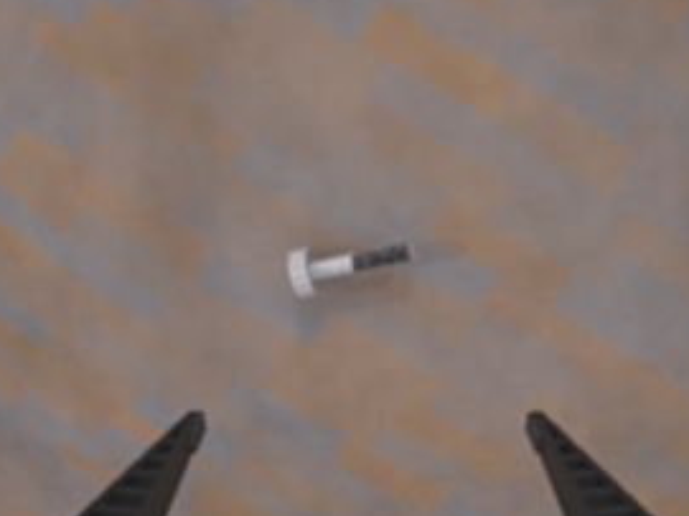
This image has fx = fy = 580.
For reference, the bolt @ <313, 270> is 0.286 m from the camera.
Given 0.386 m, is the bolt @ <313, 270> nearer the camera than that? Yes
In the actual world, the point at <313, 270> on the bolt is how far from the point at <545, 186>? Approximately 0.121 m
